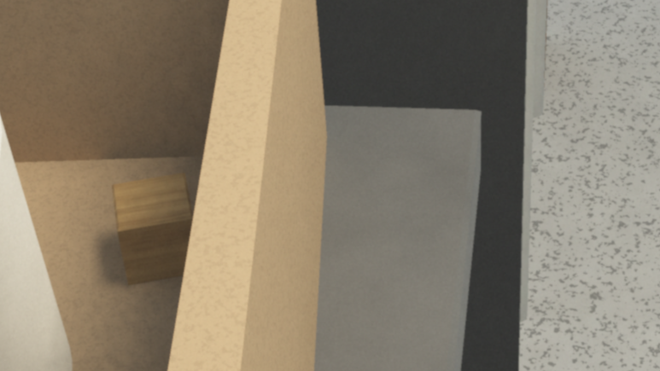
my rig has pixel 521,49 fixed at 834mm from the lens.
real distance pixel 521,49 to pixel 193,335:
586mm.
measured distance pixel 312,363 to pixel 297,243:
53mm.
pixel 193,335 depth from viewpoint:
275mm.
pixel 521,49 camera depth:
834mm.
